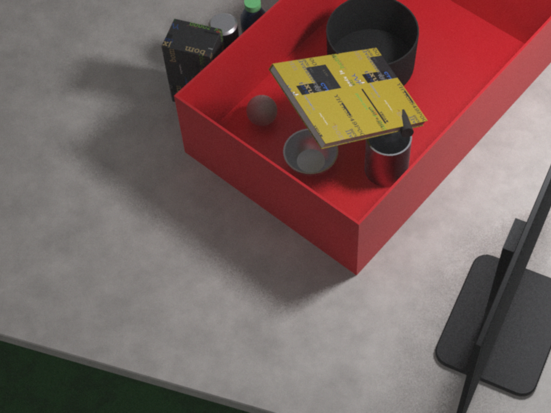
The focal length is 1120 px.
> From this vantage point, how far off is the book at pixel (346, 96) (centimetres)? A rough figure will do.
187
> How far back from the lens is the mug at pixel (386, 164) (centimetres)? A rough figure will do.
192
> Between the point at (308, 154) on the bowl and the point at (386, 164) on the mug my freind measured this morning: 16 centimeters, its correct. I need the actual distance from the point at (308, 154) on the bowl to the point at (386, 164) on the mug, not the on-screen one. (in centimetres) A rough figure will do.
16
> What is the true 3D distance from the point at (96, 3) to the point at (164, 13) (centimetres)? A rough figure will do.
14
